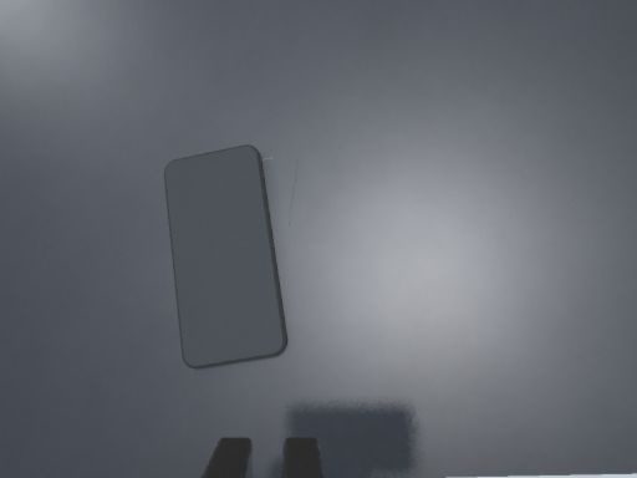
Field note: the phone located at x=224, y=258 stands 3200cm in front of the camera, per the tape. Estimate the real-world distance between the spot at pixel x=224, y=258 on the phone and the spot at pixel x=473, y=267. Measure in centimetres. 16.6cm.
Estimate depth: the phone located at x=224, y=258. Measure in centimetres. It looks closer to 34.7cm, so I'd double-check that 3200cm.
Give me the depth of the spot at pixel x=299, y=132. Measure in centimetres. 36.5cm.
